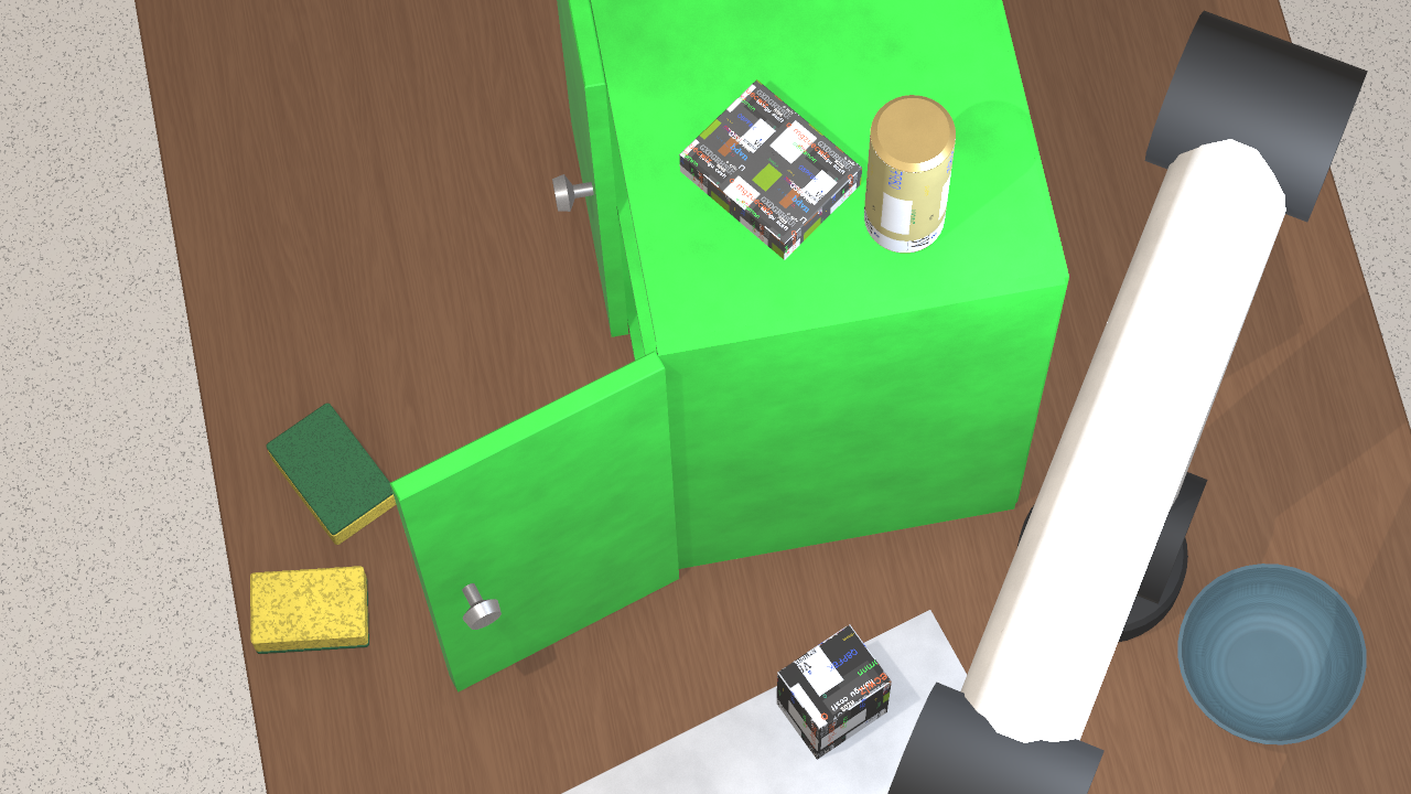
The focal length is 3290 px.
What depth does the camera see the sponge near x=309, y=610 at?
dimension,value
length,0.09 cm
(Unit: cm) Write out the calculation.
0.09 cm can't be right, so I'll go by the picture.
True size: about 8.9 cm
Endpoints: (250, 613), (367, 606)
Size in pixels = sqrt((367 - 250)^2 + (613 - 606)^2) = 117 px
Depth = focal length * true size / size in pixels = 3290 * 8.9 / 117 = 250.3 cm
